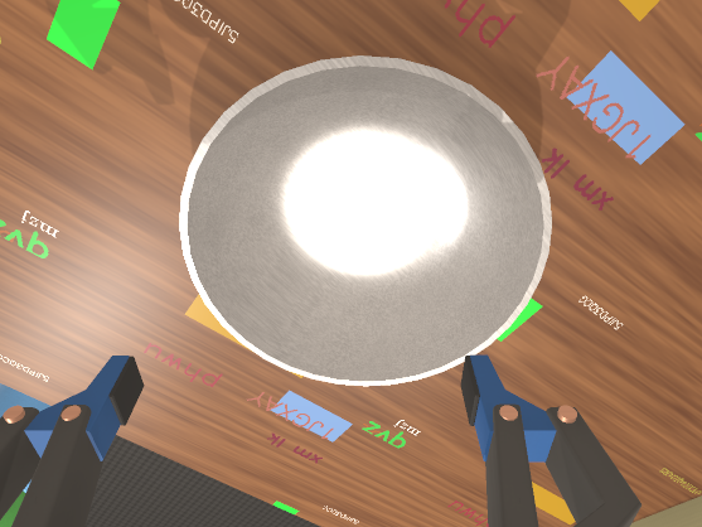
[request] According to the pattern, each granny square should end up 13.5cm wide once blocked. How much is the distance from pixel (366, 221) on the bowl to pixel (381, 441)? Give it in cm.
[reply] From pixel (366, 221) on the bowl to pixel (381, 441) it is 15.7cm.
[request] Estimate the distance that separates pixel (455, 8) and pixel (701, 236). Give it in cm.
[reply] The segment joining pixel (455, 8) and pixel (701, 236) has a length of 15.5cm.
